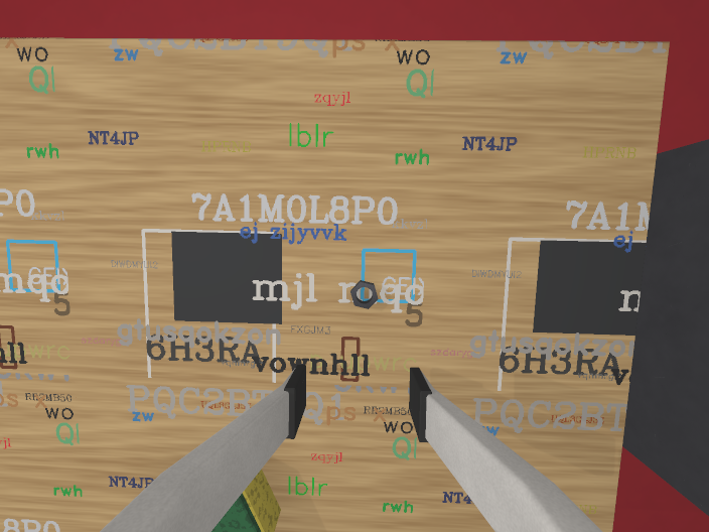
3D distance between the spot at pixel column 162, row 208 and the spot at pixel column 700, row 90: 56.8 inches
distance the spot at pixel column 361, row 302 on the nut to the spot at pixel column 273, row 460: 6.3 inches
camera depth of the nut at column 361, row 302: 9.1 inches
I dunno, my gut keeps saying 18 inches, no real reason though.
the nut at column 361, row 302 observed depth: 9.1 inches
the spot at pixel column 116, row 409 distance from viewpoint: 10.1 inches
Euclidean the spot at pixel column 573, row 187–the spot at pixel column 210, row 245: 11.3 inches
